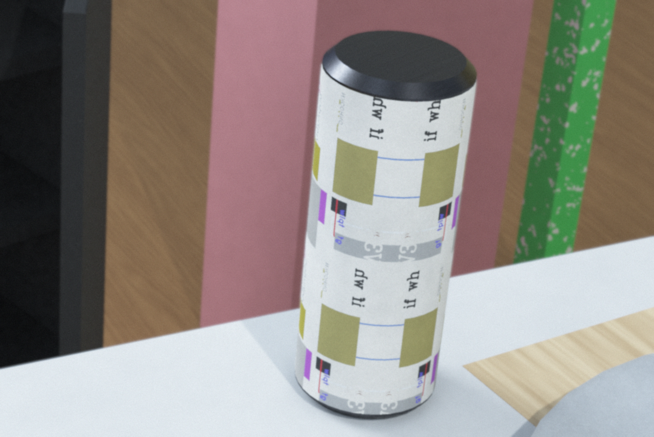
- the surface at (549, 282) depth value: 72.3 centimetres.
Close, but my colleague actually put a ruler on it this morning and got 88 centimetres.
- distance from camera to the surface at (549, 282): 88 centimetres.
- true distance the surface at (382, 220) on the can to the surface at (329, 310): 5.3 centimetres.
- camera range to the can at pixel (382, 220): 70.5 centimetres.
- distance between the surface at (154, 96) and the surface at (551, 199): 111.2 centimetres.
